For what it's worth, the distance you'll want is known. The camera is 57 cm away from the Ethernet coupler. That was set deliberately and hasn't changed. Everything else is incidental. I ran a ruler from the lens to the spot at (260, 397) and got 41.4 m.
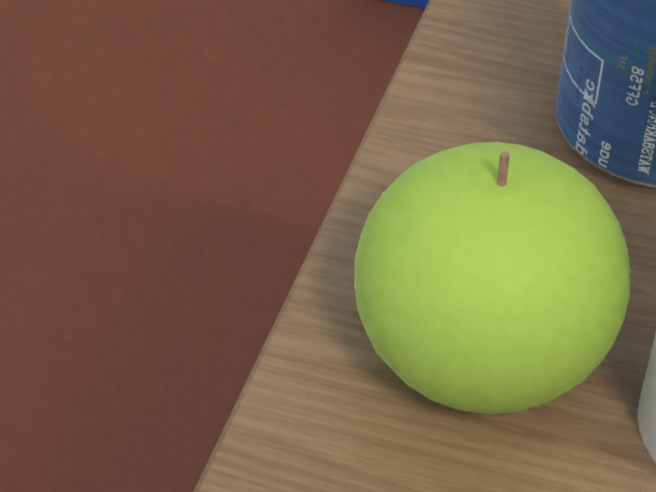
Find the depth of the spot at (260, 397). That 41.4 m doesn't fit this picture. I'd estimate 41.4 cm.
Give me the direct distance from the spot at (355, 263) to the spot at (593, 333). ~6.9 cm
